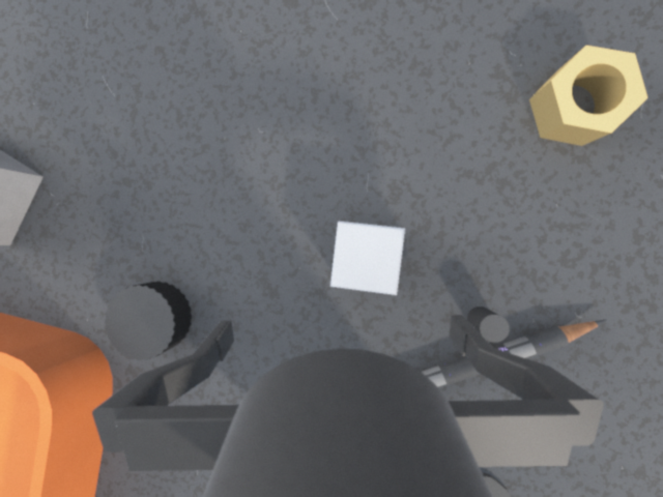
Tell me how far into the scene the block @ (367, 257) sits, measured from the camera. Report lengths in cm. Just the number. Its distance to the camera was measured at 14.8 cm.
14.8
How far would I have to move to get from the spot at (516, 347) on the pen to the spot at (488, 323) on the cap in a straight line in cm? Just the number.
2.7
